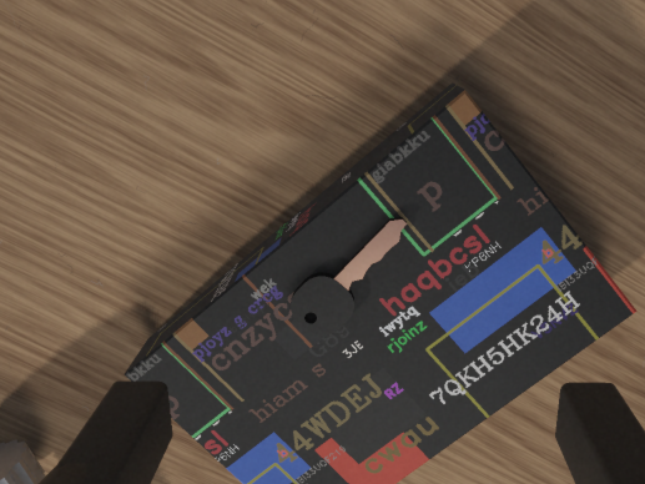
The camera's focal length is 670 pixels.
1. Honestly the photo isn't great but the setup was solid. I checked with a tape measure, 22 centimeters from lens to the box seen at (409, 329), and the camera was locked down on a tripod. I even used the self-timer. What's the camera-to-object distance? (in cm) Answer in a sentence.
The range from the camera to the box seen at (409, 329) is 22 centimeters.
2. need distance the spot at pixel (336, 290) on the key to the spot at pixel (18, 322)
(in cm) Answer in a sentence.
The segment joining the spot at pixel (336, 290) on the key and the spot at pixel (18, 322) has a length of 12.7 centimeters.
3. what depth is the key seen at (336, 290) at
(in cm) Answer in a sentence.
Measured from the camera, the key seen at (336, 290) is 21.3 centimeters away.
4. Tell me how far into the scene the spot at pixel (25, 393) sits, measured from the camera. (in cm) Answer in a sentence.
The camera depth at the spot at pixel (25, 393) is 26.7 centimeters.
